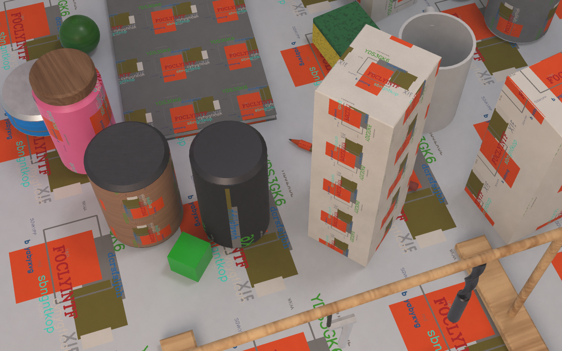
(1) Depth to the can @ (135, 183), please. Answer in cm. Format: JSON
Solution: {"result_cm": 63.4}
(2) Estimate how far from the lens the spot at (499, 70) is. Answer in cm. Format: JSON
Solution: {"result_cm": 84}
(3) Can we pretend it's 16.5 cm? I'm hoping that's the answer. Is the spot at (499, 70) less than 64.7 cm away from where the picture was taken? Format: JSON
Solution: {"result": false}
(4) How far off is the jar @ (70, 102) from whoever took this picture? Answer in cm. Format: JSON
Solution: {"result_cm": 67.2}
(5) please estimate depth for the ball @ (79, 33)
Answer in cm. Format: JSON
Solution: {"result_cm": 82.2}
